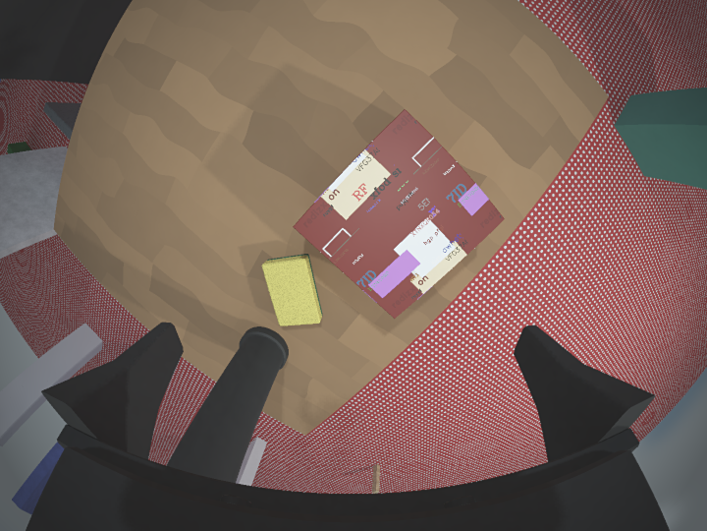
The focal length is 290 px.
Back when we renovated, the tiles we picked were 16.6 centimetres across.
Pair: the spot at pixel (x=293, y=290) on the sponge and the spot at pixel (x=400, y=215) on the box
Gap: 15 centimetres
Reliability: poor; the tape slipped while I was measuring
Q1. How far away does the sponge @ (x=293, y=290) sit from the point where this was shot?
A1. ~42.3 centimetres.

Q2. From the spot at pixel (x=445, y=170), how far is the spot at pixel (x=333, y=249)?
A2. ~15.4 centimetres.

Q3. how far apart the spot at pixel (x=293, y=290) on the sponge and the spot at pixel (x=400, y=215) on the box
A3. ~19.9 centimetres.

